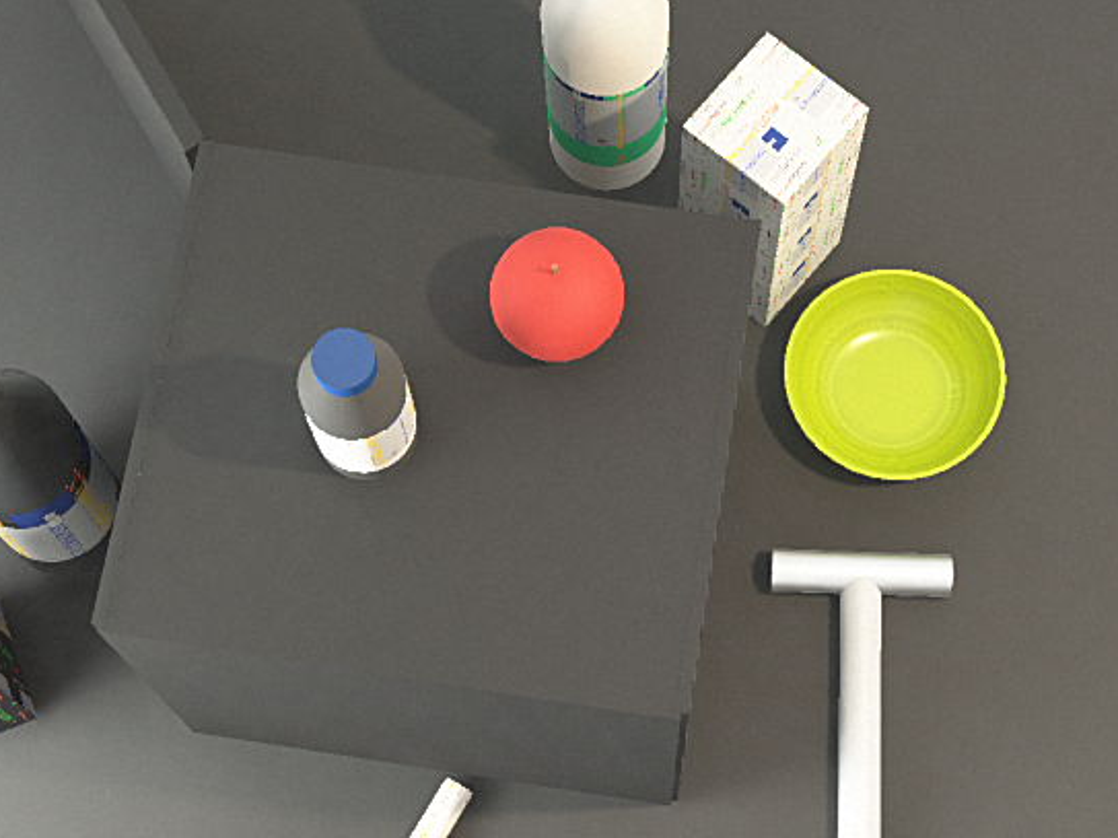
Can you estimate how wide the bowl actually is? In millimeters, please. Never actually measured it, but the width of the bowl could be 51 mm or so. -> The true width of the bowl is 137 mm.
